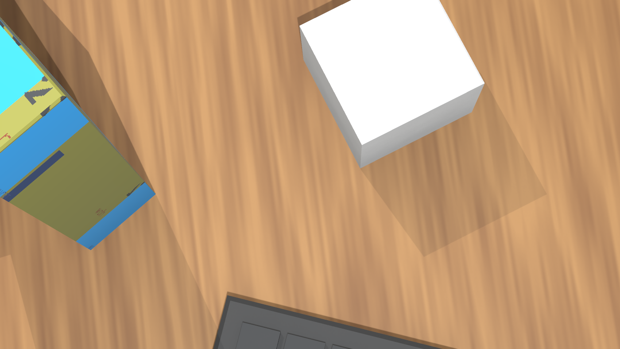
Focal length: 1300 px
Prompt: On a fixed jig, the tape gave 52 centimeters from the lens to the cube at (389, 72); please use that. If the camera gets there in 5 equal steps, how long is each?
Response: It works out to 10.4 centimeters.

